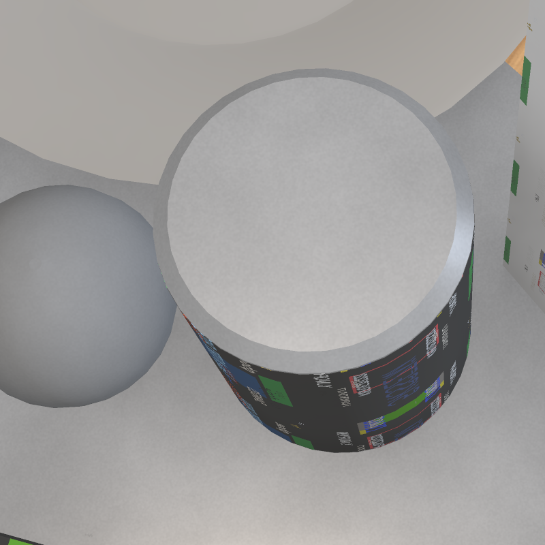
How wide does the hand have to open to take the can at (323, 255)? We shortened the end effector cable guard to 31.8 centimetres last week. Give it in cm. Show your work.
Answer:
Depth: about 35.1 cm
Edge pixels: (200, 341), (465, 168)
Span in pixels = sqrt((465 - 200)^2 + (341 - 168)^2) = 316 px
Focal length: about 1530 px
True span = depth * span in pixels / focal length = 35.1 * 316 / 1530 = 7.2 cm
